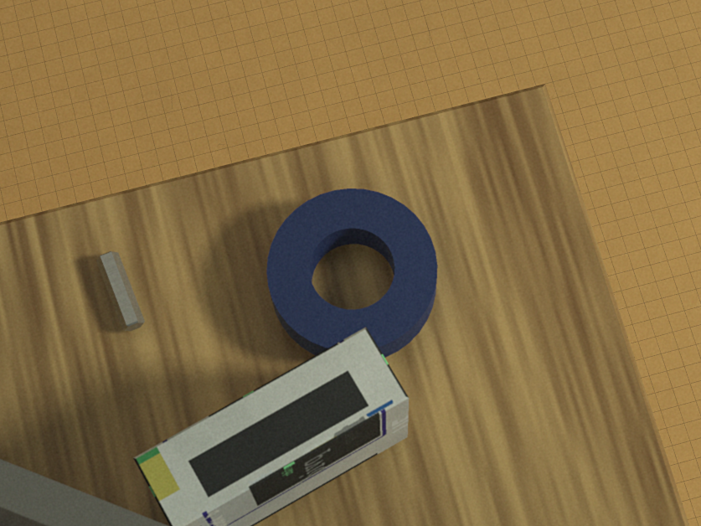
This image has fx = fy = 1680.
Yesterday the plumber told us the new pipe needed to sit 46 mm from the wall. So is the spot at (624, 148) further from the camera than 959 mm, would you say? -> yes
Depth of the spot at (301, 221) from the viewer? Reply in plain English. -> Maybe 635 mm.
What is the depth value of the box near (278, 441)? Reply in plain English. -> Somewhere near 562 mm.
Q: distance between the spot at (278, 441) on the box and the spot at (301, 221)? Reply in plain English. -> It comes to 105 mm.
